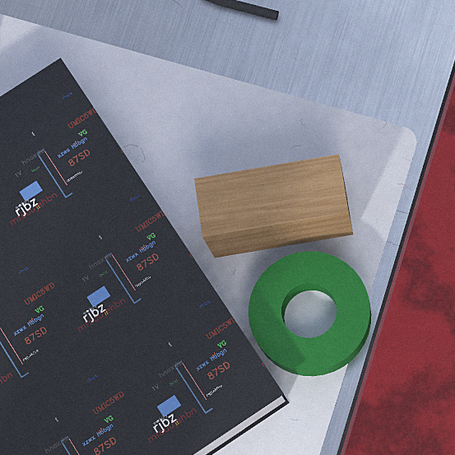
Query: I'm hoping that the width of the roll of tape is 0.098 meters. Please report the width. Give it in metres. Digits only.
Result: 0.07
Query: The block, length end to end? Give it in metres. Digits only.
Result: 0.083
